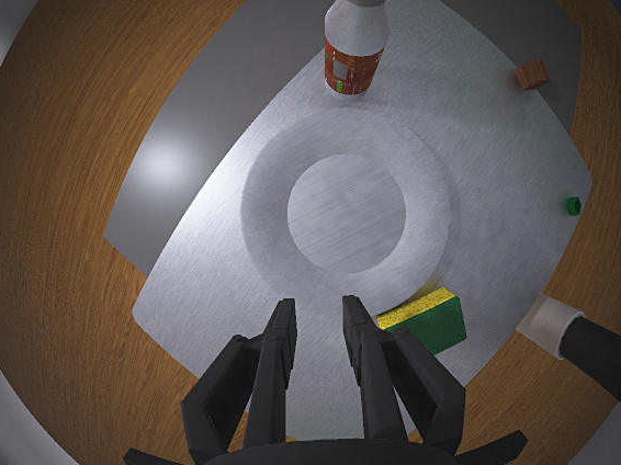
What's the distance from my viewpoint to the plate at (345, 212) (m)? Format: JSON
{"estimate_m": 0.253}
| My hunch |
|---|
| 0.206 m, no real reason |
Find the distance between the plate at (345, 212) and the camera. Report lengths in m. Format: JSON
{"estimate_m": 0.253}
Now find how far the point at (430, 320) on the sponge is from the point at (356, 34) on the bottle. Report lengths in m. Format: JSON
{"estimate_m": 0.255}
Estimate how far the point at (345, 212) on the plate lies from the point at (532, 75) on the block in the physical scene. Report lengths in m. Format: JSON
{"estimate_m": 0.322}
